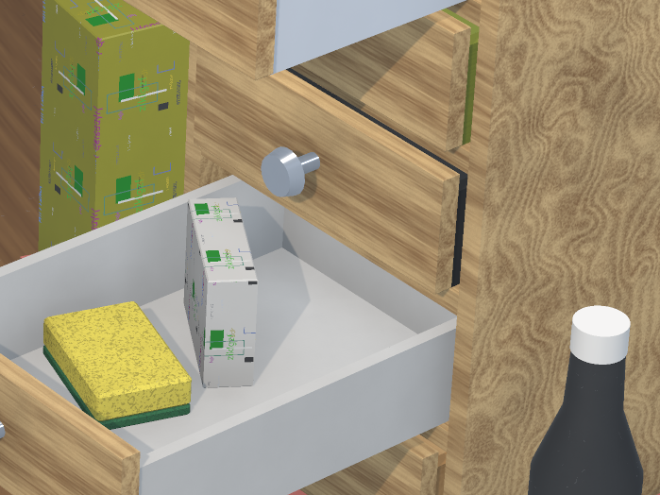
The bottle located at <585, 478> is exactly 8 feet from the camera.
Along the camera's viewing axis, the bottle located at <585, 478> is 8 feet out.
